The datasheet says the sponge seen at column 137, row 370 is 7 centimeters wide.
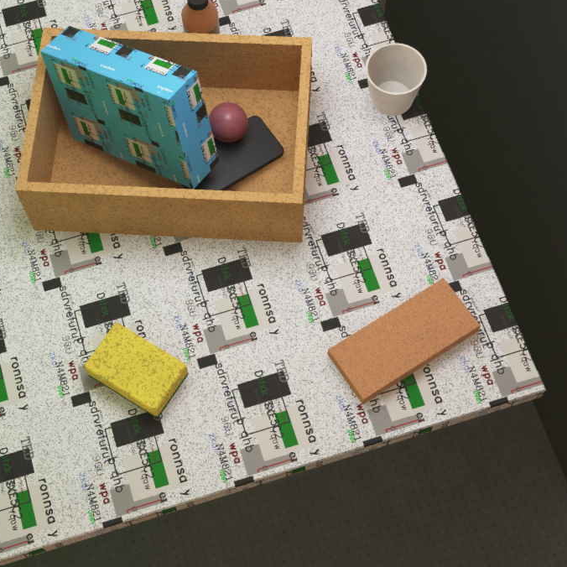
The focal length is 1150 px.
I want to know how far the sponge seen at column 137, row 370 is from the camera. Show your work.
Actual size = 7.0 cm (given)
Edge pixels: (120, 394), (152, 344)
Size in pixels = sqrt((152 - 120)^2 + (394 - 344)^2) = 59 px
Distance from the camera = focal length * actual size / size in pixels = 1150 * 7.0 / 59 = 136.4 cm
